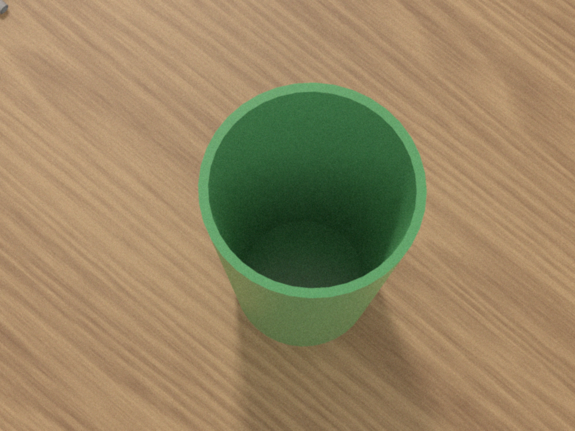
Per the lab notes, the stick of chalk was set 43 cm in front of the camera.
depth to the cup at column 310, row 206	59 cm
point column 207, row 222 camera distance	50 cm
